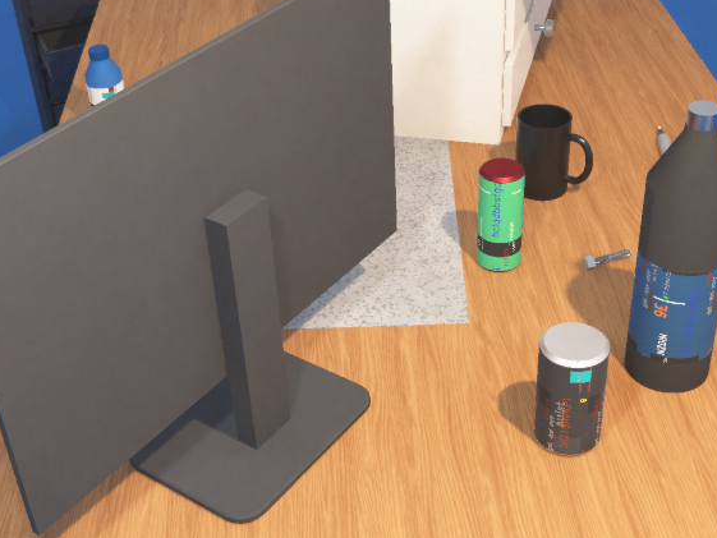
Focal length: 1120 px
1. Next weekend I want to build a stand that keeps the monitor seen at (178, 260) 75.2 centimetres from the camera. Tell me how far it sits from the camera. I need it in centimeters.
97.2
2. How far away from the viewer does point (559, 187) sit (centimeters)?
148.7
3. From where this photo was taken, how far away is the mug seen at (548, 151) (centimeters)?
144.9
